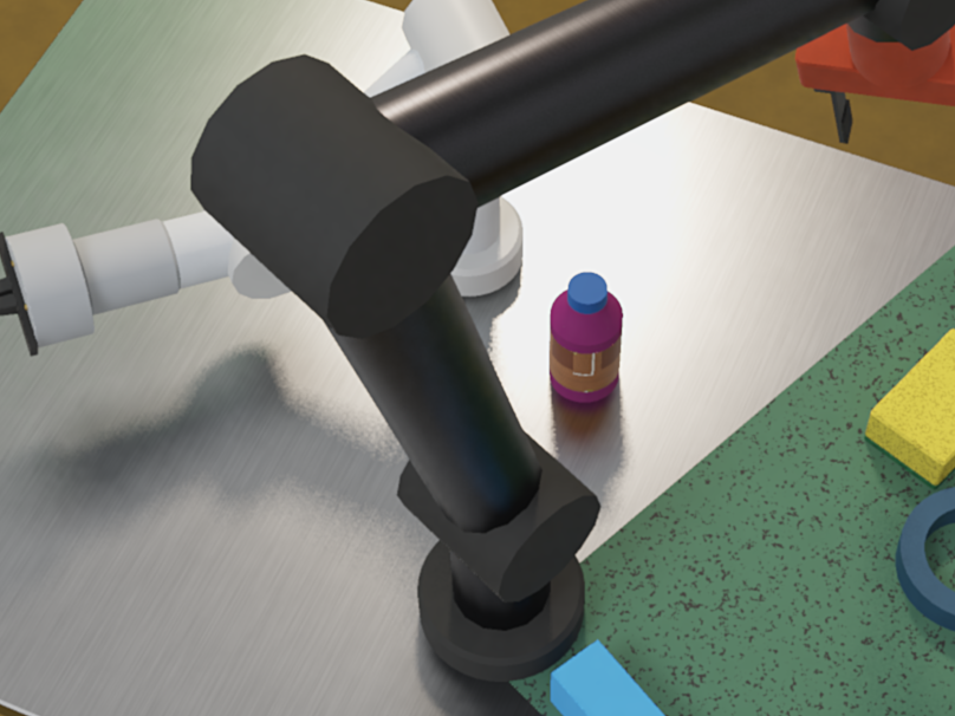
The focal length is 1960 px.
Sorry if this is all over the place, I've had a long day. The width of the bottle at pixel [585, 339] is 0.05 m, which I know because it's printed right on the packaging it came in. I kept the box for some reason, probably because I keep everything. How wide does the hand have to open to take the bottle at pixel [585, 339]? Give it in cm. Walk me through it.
Physical size = 5.0 cm (given)
So the width is 5.0 cm.
